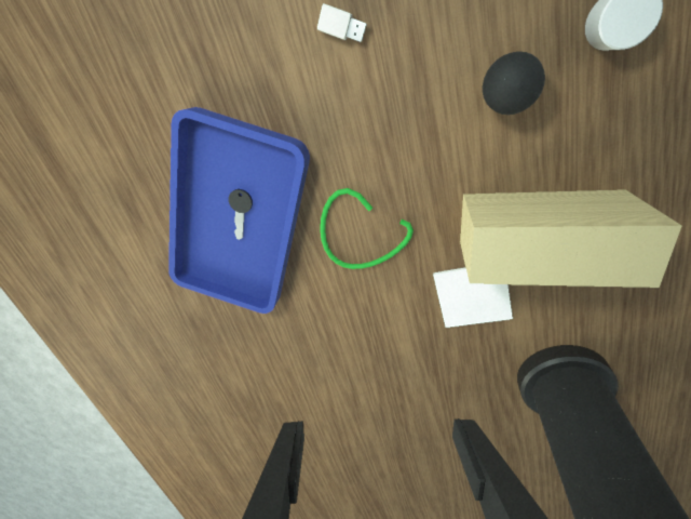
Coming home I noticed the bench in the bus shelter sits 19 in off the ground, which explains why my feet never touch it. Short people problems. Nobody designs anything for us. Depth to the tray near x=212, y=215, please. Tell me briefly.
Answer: Around 14.5 in.
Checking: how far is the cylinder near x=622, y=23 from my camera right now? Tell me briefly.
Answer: That's 8.9 in.
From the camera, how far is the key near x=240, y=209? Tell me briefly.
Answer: Somewhere near 14 in.
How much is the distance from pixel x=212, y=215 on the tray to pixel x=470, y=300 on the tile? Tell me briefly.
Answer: Around 10.7 in, point to point.
